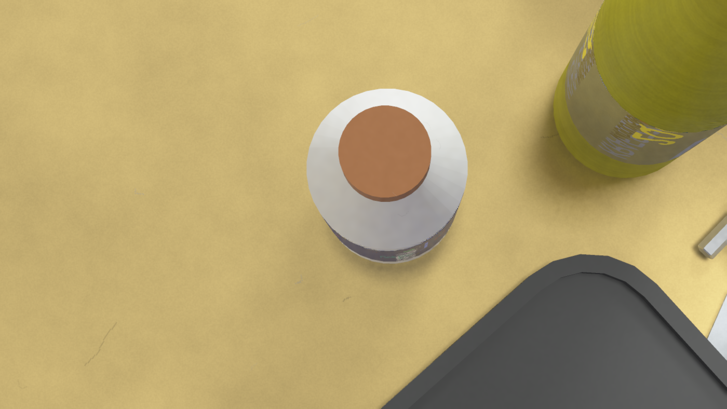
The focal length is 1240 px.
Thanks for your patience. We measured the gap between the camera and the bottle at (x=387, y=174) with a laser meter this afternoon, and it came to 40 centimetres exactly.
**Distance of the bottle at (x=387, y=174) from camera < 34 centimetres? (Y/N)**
N

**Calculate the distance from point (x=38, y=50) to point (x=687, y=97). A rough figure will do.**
Going straight from point (x=38, y=50) to point (x=687, y=97) covers 29 centimetres.

